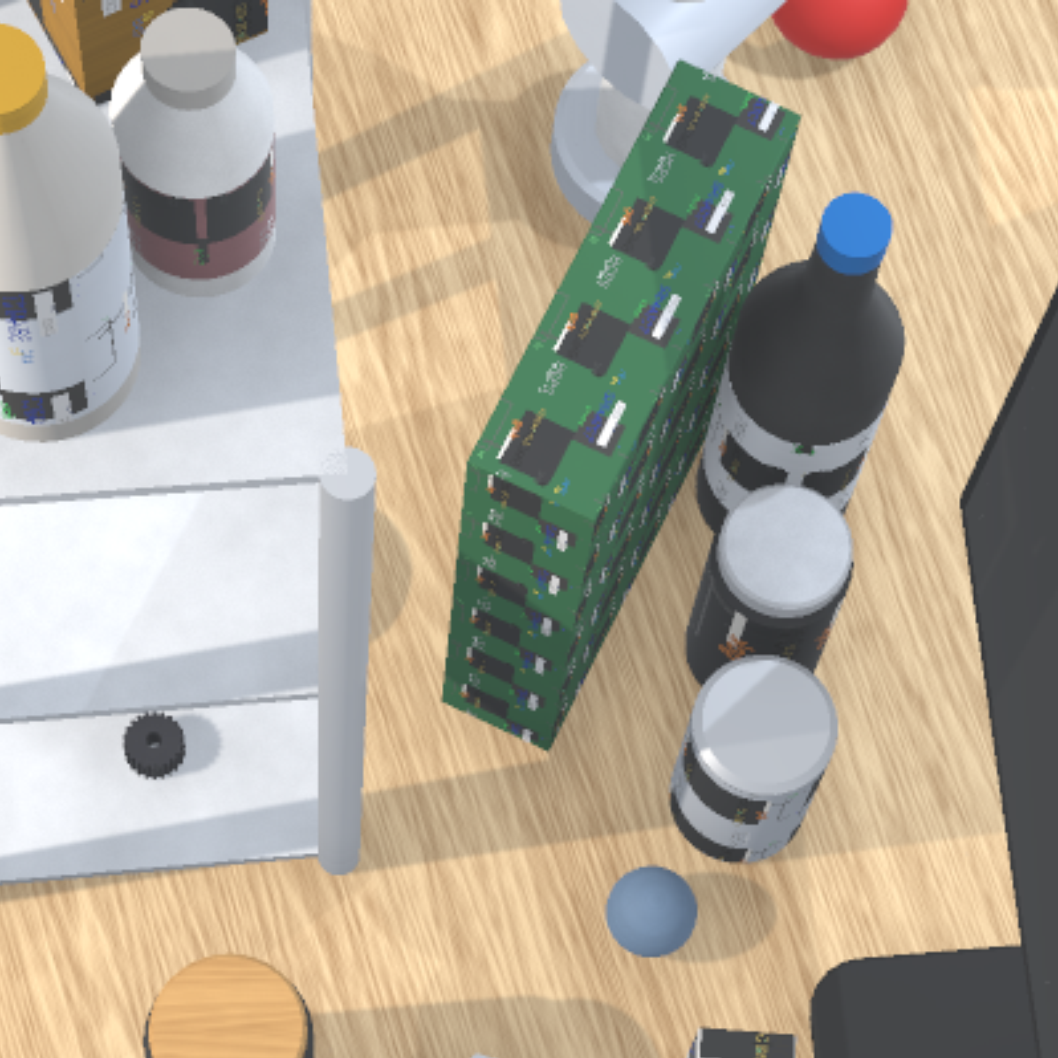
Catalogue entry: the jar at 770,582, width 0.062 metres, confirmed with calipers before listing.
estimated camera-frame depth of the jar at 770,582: 1.616 metres
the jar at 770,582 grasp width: 0.062 metres
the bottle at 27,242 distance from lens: 1.099 metres
